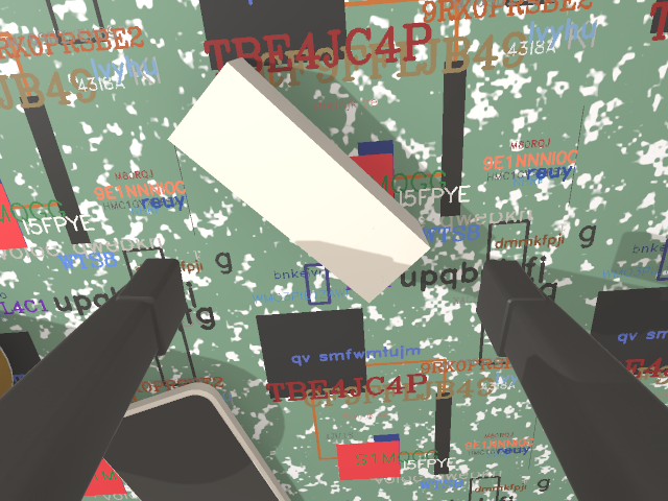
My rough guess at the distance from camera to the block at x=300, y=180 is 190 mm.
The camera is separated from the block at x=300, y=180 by 157 mm.
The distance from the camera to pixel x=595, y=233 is 196 mm.
